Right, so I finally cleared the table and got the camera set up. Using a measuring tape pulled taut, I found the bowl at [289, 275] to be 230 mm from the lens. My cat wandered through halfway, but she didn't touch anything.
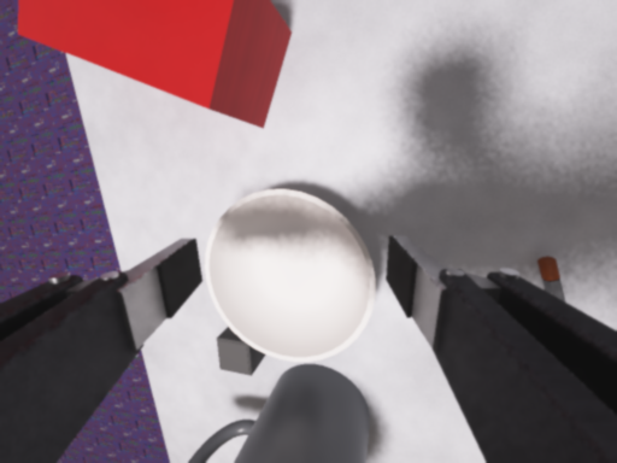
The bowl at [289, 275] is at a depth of 230 mm.
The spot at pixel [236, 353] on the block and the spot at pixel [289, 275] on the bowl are 82 mm apart.
